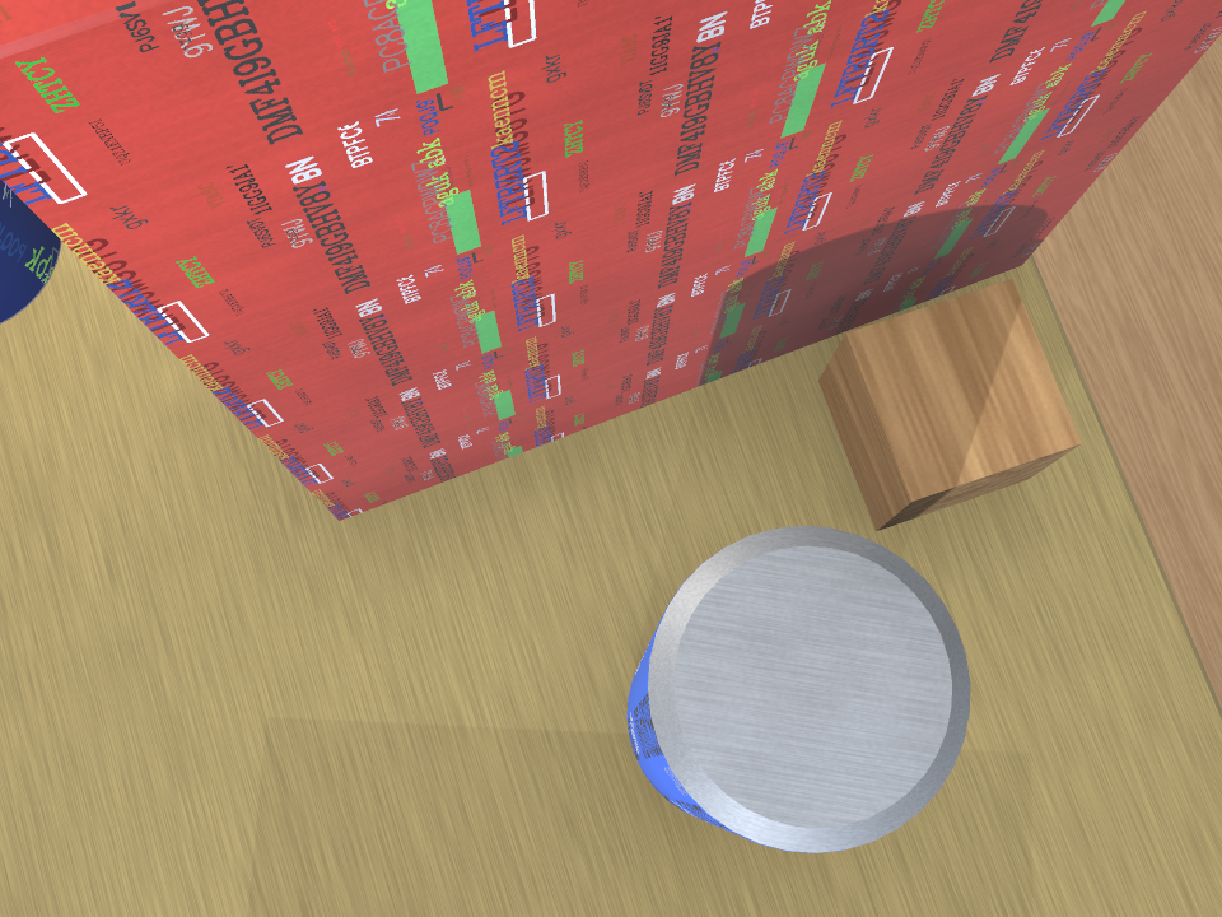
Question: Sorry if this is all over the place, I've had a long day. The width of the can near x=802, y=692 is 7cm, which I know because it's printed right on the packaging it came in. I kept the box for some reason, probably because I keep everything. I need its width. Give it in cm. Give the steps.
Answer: Real span = 7.0 cm (given)
Answer: 7.0 cm
